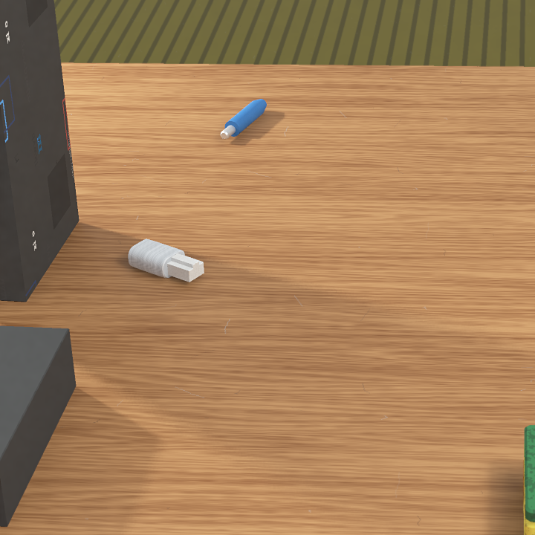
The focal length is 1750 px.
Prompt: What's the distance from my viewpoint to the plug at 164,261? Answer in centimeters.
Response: 90 centimetres

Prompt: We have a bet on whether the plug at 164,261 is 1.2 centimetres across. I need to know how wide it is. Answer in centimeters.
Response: 1.8 centimetres

